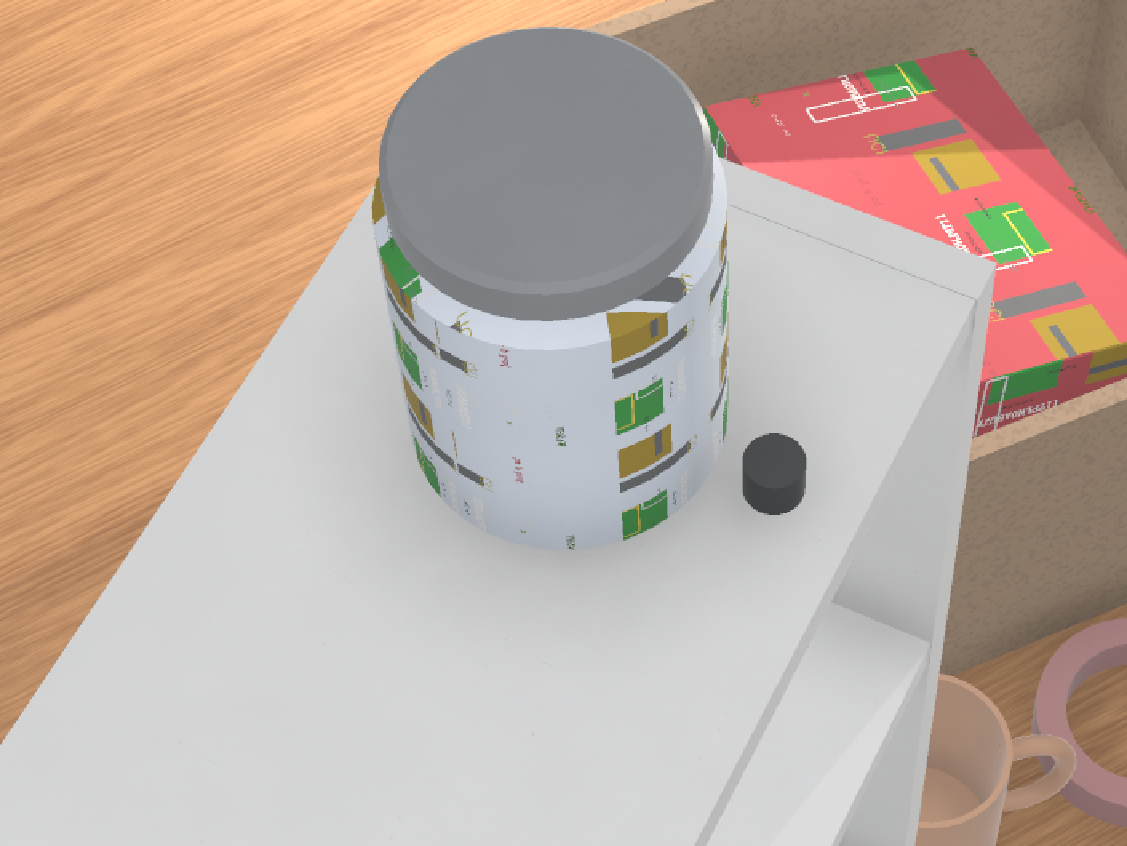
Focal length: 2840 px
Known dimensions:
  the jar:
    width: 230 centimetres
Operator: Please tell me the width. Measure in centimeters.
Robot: Roughly 8 centimetres. The 230 centimetres figure must have the wrong number or unit.
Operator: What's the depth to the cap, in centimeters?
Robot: 75 centimetres
